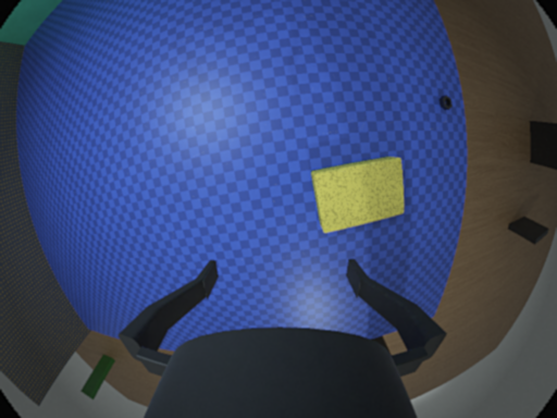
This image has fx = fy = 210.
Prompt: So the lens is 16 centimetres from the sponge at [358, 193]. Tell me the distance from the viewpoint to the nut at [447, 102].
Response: ~14.6 centimetres.

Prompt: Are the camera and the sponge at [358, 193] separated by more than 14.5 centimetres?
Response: Yes.

